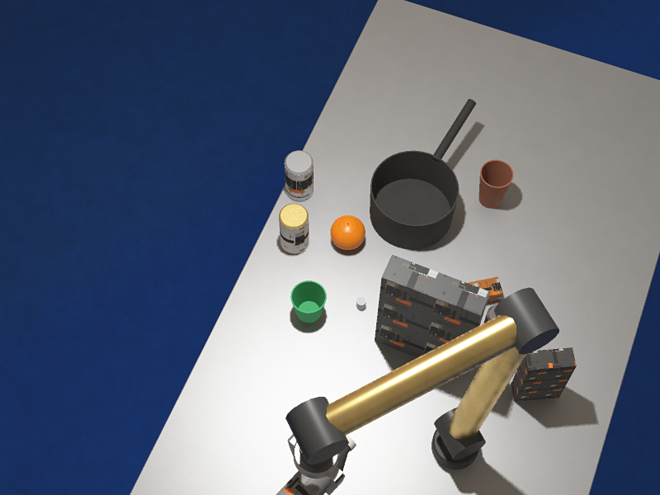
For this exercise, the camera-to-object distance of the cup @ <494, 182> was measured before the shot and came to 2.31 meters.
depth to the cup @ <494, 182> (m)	2.31
